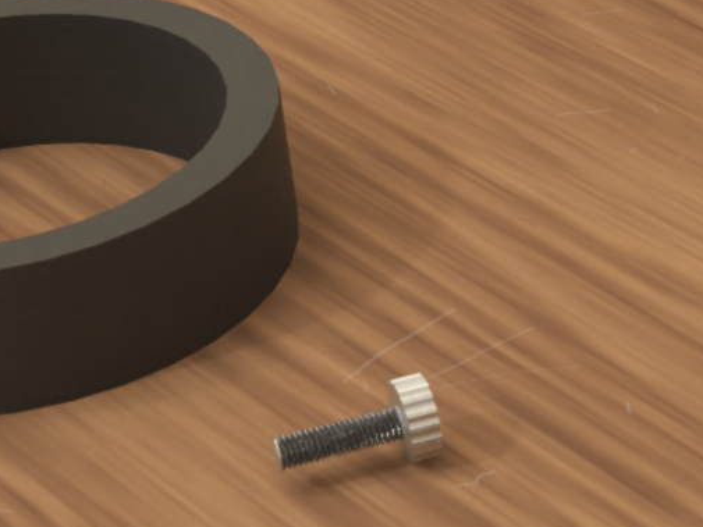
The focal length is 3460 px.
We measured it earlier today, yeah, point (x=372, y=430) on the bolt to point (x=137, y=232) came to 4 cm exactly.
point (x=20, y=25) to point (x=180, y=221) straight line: 6.3 cm
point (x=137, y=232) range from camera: 40.7 cm
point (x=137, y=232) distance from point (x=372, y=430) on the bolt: 4 cm
